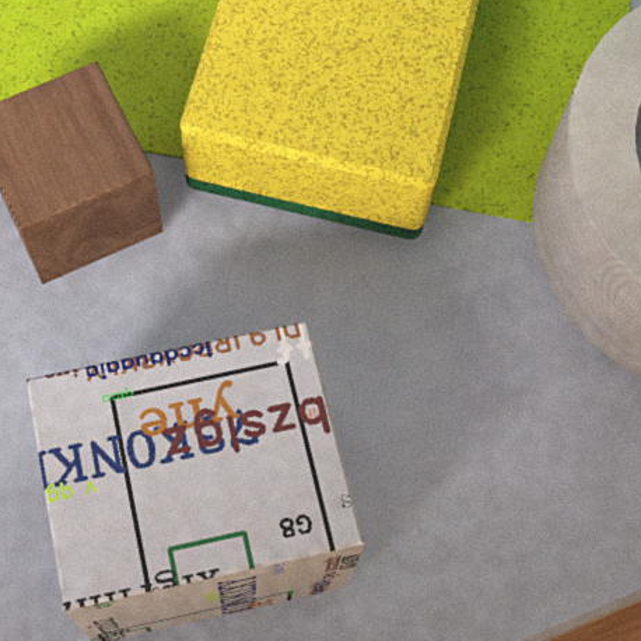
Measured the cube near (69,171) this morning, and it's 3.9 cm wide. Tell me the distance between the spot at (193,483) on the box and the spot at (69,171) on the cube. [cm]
9.9 cm

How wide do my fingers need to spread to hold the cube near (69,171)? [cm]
3.9 cm

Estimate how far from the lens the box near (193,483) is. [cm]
29.1 cm

